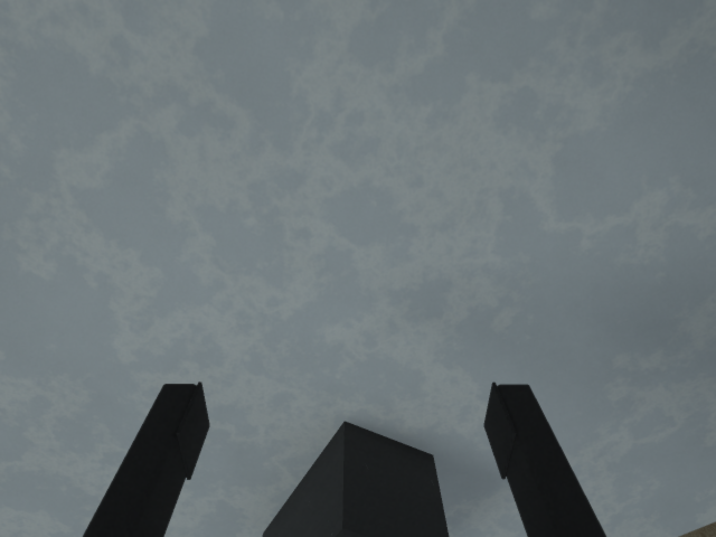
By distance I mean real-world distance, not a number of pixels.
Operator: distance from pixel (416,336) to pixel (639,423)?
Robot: 13.8 centimetres
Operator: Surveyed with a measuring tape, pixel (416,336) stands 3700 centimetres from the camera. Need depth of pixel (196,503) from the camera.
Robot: 27 centimetres
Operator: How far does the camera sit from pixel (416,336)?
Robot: I think there's been a mix-up: it looks like 21.4 centimetres, not 3700 centimetres.
